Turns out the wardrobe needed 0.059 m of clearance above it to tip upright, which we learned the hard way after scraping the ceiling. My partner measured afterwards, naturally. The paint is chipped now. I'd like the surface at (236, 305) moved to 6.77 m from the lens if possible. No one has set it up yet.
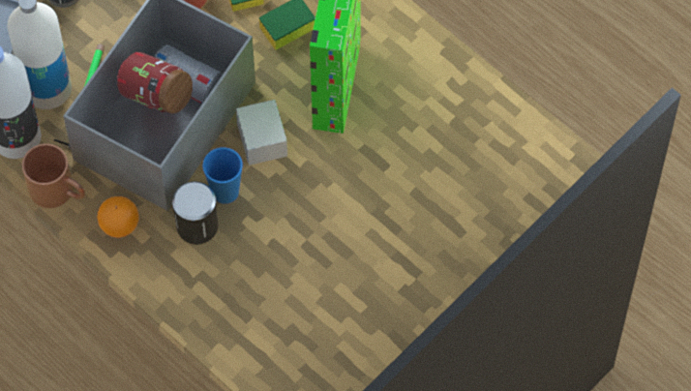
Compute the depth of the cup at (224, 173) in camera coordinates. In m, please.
4.45 m
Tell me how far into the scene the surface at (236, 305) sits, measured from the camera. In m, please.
4.36 m
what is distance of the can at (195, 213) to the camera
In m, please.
4.32 m
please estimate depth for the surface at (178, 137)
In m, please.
4.5 m
